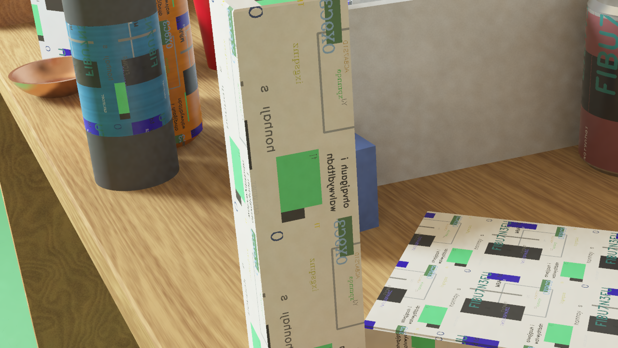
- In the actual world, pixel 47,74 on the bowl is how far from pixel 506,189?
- around 47.7 cm
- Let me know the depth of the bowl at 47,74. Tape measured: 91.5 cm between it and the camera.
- 91.5 cm
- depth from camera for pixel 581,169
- around 63.7 cm
